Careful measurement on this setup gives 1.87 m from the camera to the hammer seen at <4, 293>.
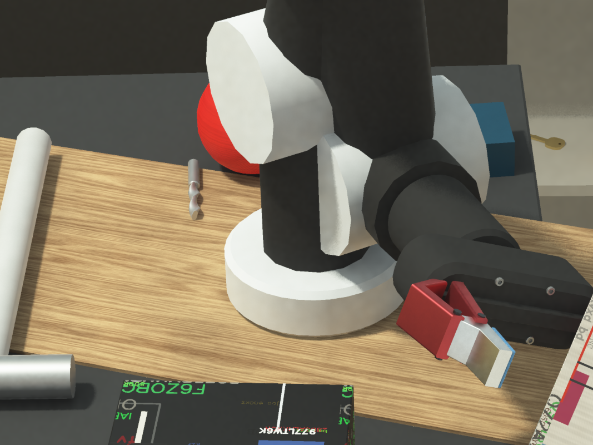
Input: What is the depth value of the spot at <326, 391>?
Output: 1.65 m
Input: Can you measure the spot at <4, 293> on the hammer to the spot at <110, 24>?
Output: 0.77 m
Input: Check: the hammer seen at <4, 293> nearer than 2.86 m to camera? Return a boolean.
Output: True
